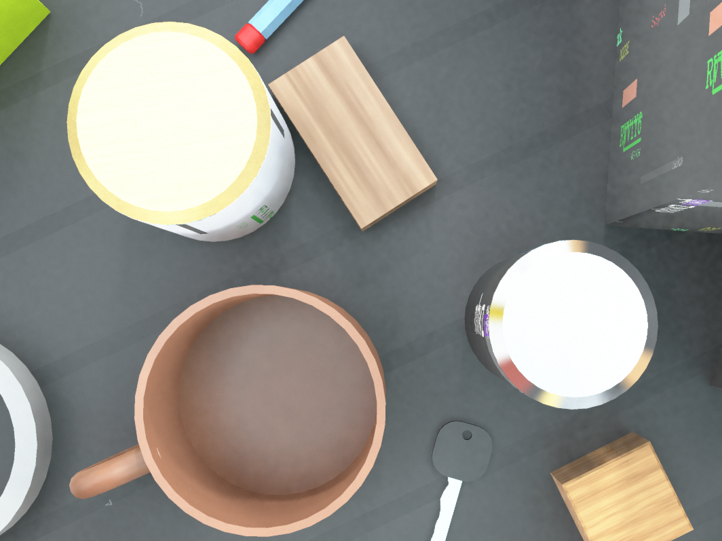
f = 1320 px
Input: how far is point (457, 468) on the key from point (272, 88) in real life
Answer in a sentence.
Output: They're about 6.7 inches apart.
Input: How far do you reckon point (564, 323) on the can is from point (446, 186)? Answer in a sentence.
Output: They're about 5.8 inches apart.
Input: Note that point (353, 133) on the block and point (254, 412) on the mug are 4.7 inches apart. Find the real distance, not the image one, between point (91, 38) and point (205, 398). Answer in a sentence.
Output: It comes to 6.1 inches.
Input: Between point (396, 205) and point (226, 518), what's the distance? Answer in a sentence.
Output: It comes to 5.5 inches.
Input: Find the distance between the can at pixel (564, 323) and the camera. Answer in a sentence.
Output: It's 16 inches away.
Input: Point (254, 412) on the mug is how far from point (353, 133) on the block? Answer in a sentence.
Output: It comes to 4.7 inches.
